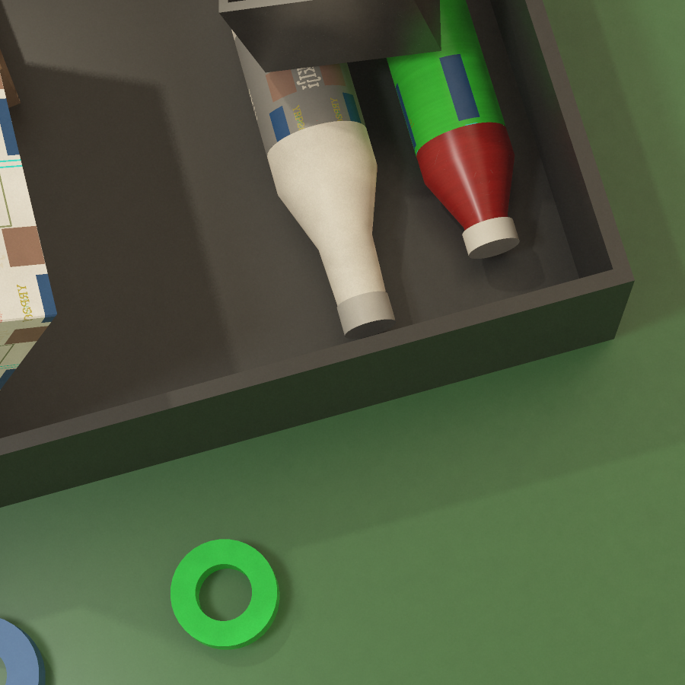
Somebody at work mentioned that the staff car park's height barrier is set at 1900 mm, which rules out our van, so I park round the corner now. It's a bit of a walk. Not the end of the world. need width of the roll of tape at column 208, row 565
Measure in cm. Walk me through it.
Depth ≈ 109.6 cm
Endpoints: (170, 594), (278, 594)
Size in pixels = 278 − 170 = 108 px
Focal length ≈ 1960 px
Actual size = depth × size in pixels / focal length = 109.6 × 108 / 1960 = 6.0 cm
